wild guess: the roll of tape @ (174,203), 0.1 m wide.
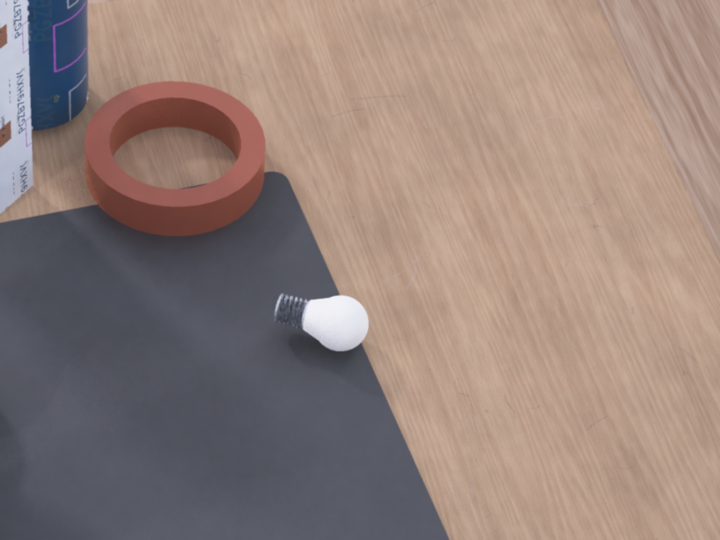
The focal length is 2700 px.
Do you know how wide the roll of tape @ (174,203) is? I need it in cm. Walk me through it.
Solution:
Depth ≈ 155.4 cm
Edges: (85, 158), (264, 158)
Size in pixels = 264 − 85 = 179 px
Physical size = depth × size in pixels / focal length = 155.4 × 179 / 2700 = 10.3 cm
